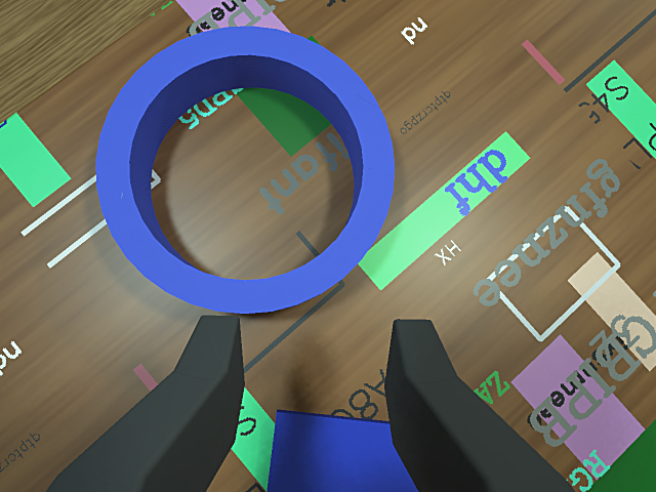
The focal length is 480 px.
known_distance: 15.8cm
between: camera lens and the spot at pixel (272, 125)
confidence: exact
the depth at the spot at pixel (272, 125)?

15.8cm

